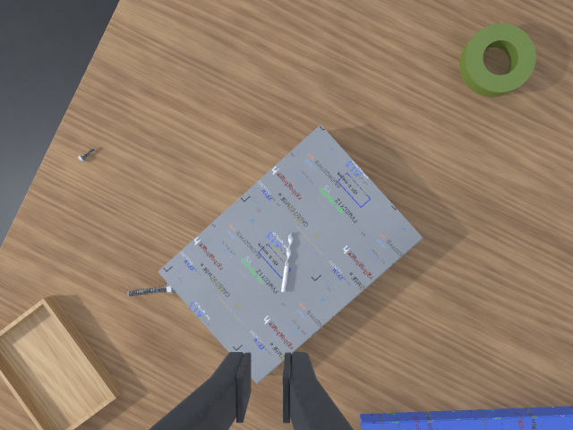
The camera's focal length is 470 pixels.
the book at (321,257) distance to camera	44 cm
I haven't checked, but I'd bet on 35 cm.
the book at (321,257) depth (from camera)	44 cm
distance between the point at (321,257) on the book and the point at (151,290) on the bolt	17 cm
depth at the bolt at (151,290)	47 cm
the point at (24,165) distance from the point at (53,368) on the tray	107 cm
